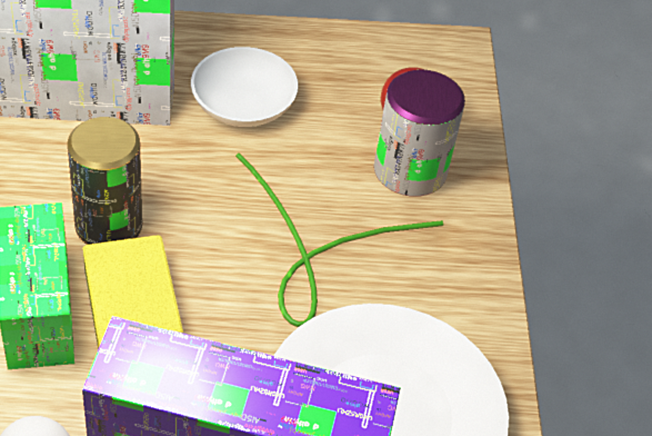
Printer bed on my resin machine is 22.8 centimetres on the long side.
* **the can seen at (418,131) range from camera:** 119.5 centimetres
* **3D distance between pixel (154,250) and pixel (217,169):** 15.2 centimetres
